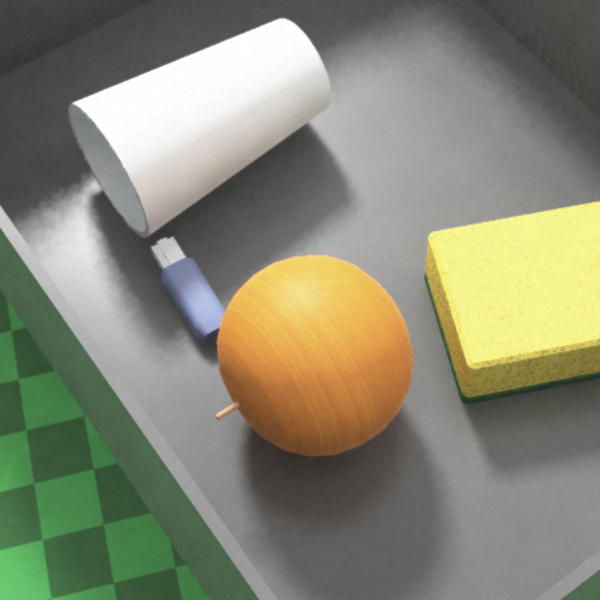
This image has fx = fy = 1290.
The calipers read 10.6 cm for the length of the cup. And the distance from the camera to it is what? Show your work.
Real size = 10.6 cm, as given
Opposite edges: (94, 177), (322, 63)
Size in pixels = √((322 - 94)² + (177 - 63)²) = 255 px
Depth = focal length · real size / size in pixels = 1290 · 10.6 / 255 = 53.6 cm
